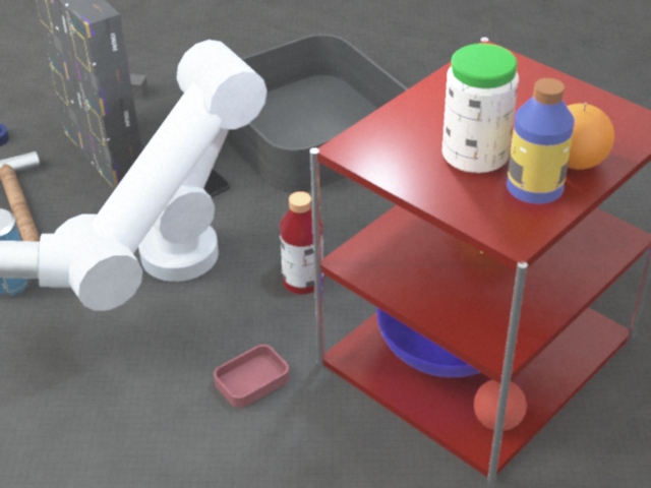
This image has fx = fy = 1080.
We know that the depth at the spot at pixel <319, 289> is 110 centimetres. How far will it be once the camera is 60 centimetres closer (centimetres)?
50 centimetres.
